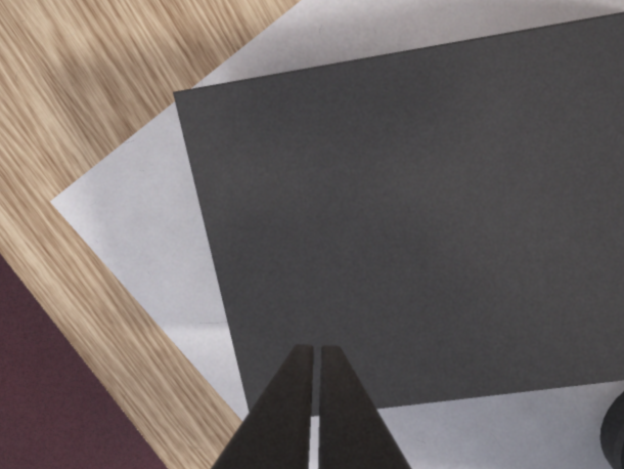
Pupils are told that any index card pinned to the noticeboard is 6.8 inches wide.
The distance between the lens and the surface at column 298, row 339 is 8.8 inches.
